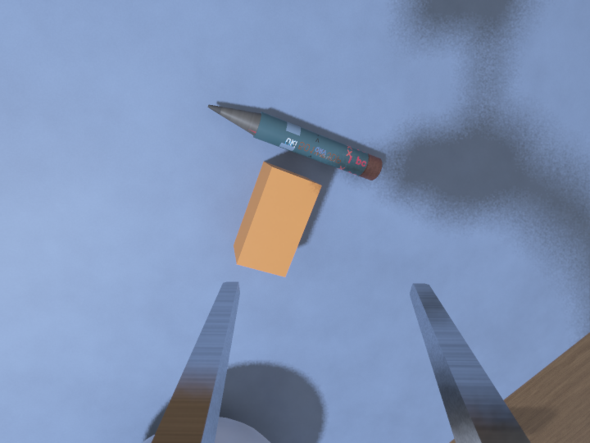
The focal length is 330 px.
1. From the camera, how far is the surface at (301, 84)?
0.22 meters
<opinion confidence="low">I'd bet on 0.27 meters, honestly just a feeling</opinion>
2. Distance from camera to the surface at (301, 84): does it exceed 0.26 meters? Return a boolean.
false
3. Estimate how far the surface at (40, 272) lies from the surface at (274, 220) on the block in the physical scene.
0.16 meters
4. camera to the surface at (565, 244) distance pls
0.32 meters
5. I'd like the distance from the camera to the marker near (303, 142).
0.22 meters
